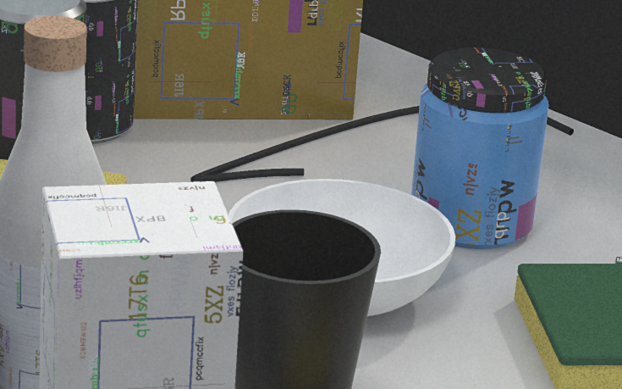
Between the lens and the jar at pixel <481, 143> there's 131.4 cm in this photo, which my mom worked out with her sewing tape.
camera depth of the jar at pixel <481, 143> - 131.4 cm
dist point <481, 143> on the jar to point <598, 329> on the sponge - 15.6 cm
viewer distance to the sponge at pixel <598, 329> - 121.7 cm
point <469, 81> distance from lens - 131.4 cm
